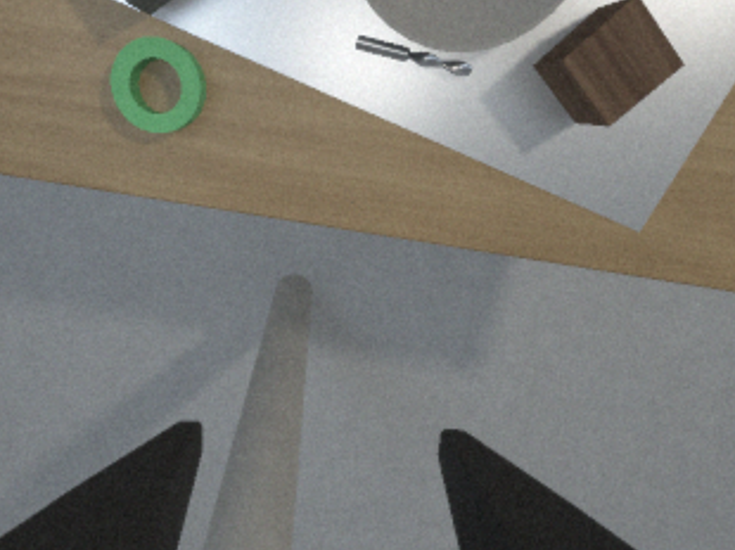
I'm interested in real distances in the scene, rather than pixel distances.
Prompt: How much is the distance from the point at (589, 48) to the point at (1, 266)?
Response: 1387 mm or so.

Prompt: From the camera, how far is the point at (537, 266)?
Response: Close to 1366 mm.

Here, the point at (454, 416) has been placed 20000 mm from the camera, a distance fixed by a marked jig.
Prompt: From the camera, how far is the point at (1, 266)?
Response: It's roughly 1270 mm from the lens.

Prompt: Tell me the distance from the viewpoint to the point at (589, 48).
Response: Maybe 320 mm.

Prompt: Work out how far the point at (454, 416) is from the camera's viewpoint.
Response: 20000 mm can't be right. It looks like about 1471 mm.

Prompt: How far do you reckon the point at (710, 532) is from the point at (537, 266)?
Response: Straight line: 970 mm.

